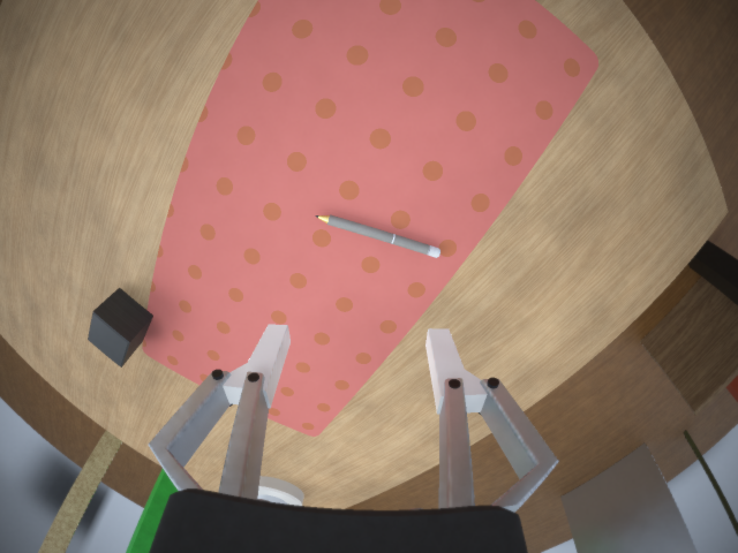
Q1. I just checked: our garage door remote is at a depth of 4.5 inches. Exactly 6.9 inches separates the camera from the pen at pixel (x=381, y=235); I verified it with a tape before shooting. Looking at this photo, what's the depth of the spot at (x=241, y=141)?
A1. 6.2 inches.

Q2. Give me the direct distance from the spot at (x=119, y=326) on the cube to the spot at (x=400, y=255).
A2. 7.6 inches

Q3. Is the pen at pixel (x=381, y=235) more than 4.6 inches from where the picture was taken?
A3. Yes

